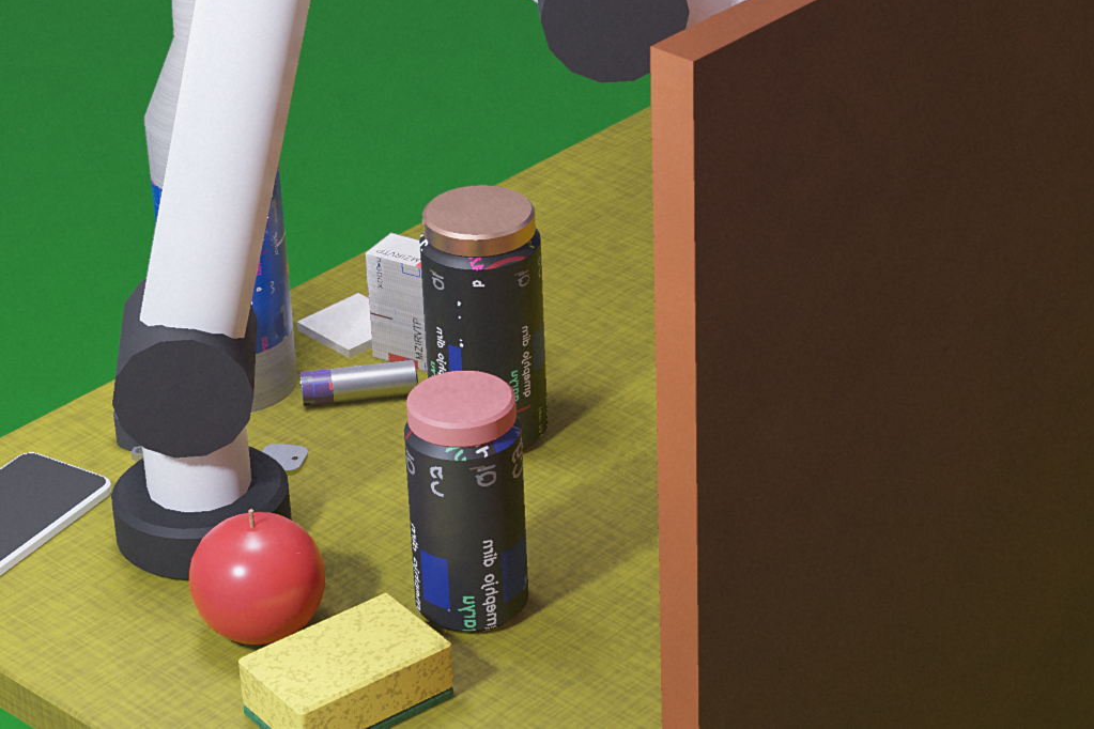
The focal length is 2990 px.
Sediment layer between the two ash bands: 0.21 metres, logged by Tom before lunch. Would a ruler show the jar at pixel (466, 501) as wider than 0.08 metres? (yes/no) No
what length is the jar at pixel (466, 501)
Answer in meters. 0.14 metres
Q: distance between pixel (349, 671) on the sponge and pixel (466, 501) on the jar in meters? 0.11 metres
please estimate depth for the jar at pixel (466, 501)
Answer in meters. 1.59 metres
